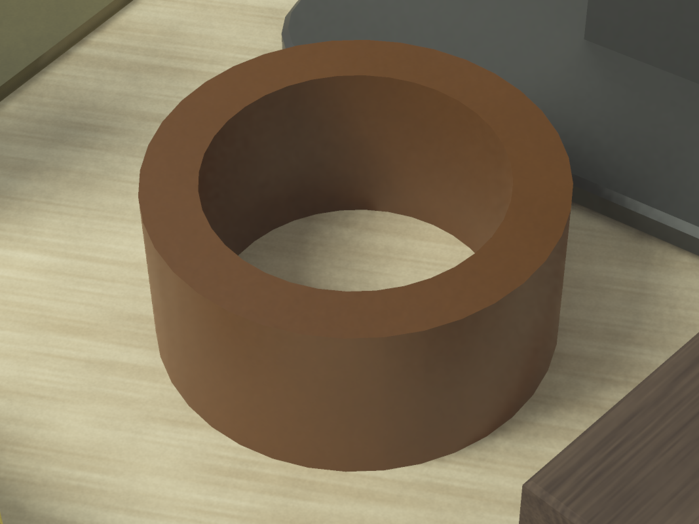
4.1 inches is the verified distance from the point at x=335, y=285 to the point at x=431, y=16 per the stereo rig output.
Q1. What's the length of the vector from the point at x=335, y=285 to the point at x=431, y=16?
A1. I get 4.1 inches.

